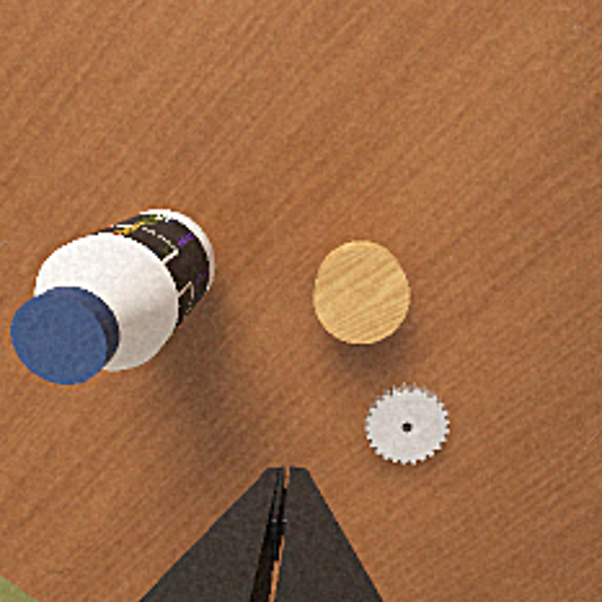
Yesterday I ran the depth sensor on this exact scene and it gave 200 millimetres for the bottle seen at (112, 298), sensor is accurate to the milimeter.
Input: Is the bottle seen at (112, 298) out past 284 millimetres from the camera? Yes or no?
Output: No.
